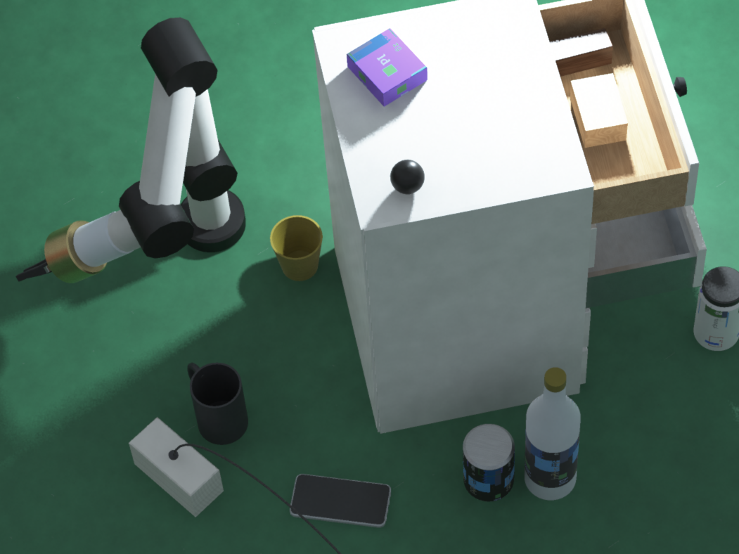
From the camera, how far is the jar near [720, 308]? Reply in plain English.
Maybe 347 cm.
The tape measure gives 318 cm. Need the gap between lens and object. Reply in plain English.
318 cm.
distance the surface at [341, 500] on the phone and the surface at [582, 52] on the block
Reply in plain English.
It comes to 68 cm.
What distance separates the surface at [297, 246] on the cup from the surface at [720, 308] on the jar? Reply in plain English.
Straight line: 61 cm.
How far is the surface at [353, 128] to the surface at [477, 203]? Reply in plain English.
Straight line: 19 cm.
